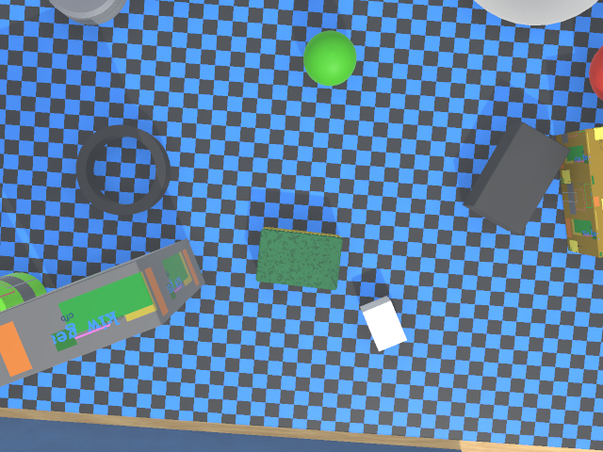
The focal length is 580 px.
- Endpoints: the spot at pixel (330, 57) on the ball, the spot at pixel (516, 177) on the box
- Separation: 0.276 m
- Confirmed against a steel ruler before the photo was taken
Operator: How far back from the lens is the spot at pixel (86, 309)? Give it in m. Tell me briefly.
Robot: Depth: 0.541 m.
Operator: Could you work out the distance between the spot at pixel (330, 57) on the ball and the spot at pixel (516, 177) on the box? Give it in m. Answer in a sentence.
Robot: The stated value is 0.276 m.
